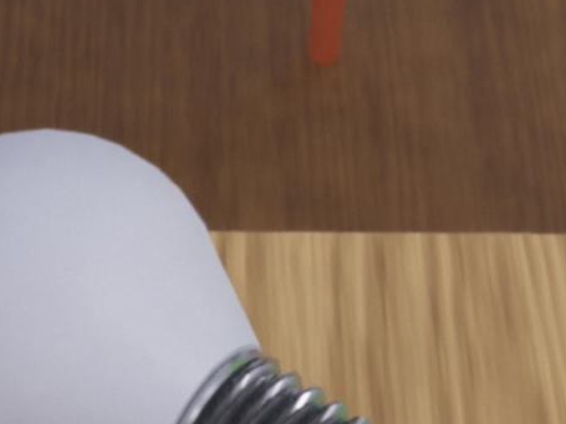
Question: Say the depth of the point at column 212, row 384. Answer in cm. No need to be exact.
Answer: 27 centimeters

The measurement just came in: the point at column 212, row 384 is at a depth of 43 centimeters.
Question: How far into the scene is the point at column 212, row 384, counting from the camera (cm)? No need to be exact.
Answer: 43 centimeters

